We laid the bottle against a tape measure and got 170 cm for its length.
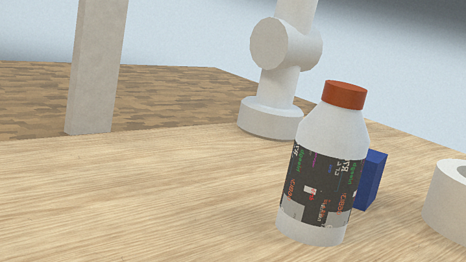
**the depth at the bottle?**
38.5 cm

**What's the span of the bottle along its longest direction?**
About 11.5 cm, going by the photo. Is 170 cm a typo?

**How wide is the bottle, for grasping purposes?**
5 cm

